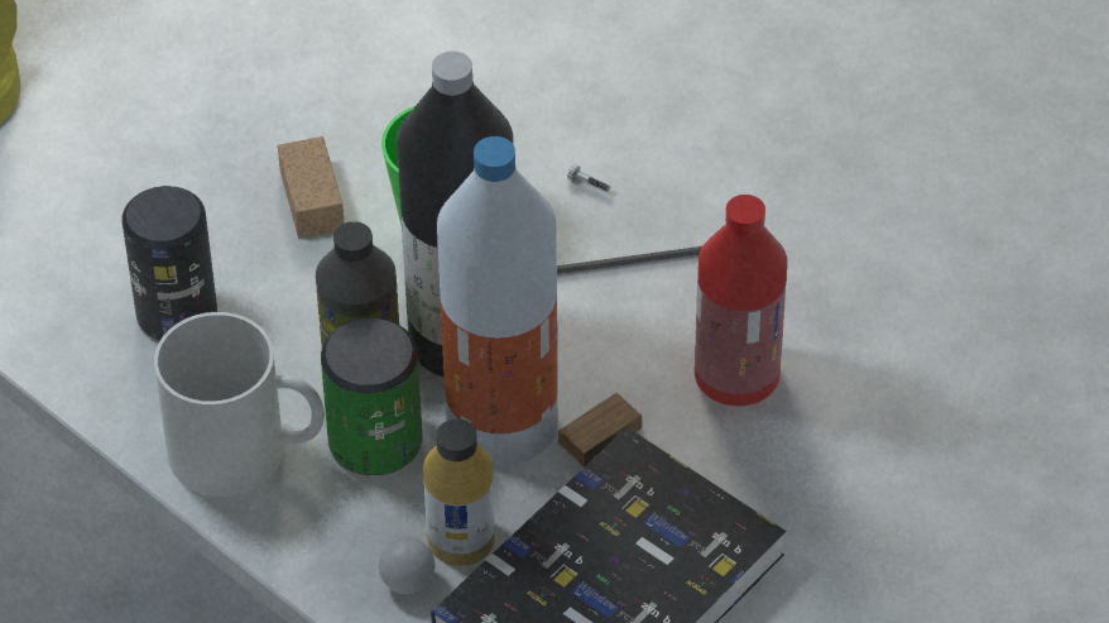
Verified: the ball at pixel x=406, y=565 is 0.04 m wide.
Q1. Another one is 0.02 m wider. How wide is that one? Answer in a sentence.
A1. That comes to 0.06 m.

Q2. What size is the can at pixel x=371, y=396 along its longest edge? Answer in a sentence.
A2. The longest visible dimension of the can at pixel x=371, y=396 is 0.12 m.

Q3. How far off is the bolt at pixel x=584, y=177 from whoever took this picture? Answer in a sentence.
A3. The bolt at pixel x=584, y=177 sits 2.68 m from the camera.

